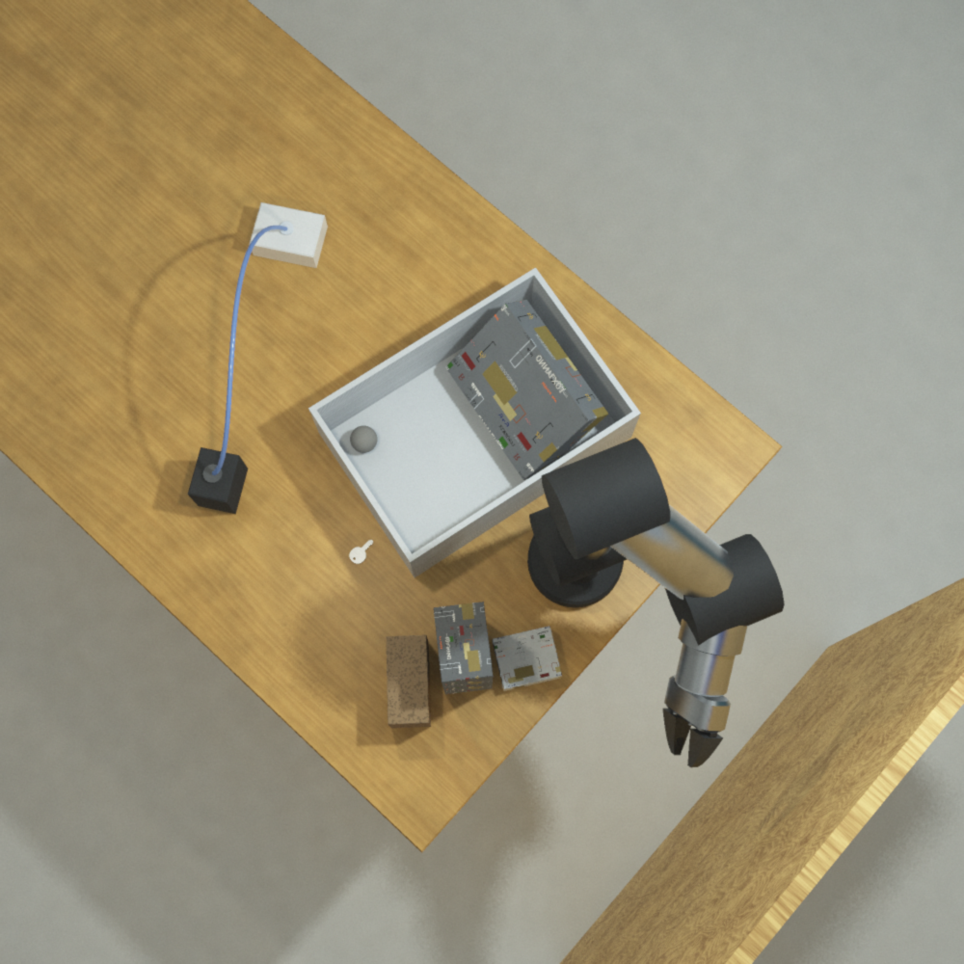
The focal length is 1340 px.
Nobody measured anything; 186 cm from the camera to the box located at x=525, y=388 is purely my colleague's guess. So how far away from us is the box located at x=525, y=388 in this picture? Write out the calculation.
True span ≈ 15.9 cm
Edge pixels: (480, 418), (567, 356)
Apparent span = √((567 − 480)² + (418 − 356)²) = 107 px
Distance = focal length × true span ÷ apparent span = 1340 × 15.9 ÷ 107 = 199.1 cm
